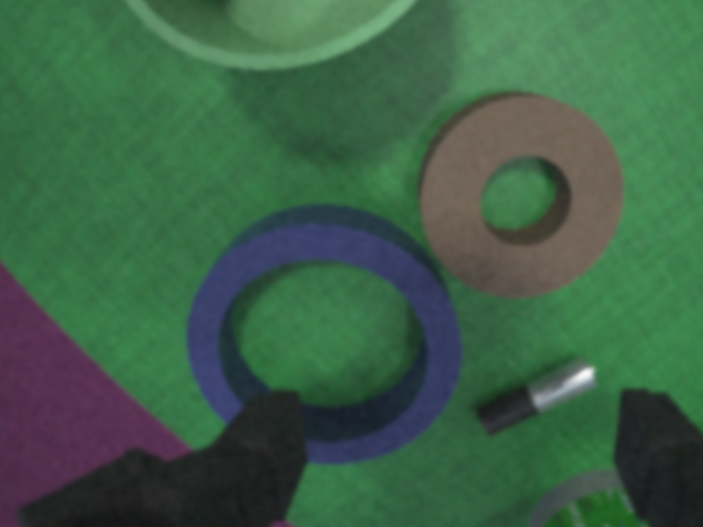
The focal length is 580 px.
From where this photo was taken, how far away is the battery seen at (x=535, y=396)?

223 millimeters

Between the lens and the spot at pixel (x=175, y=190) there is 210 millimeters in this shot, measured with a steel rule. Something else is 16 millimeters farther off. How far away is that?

226 millimeters

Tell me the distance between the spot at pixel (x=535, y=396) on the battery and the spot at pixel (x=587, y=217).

79 millimeters

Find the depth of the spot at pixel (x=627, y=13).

178 millimeters

